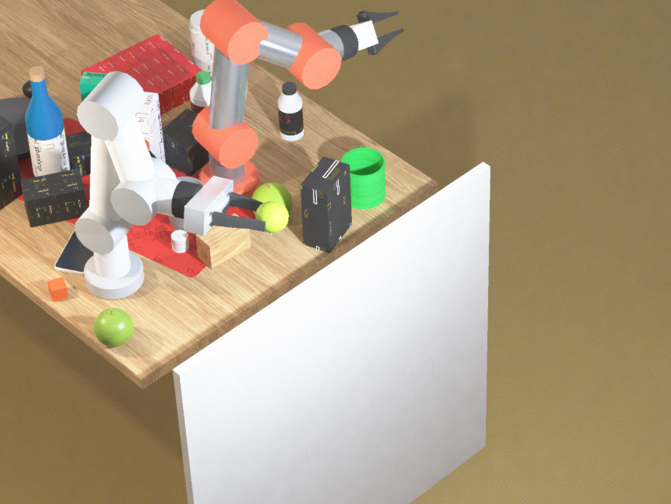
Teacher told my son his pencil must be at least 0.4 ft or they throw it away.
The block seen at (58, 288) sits 15.1 ft from the camera.
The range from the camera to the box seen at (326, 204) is 15.1 ft.
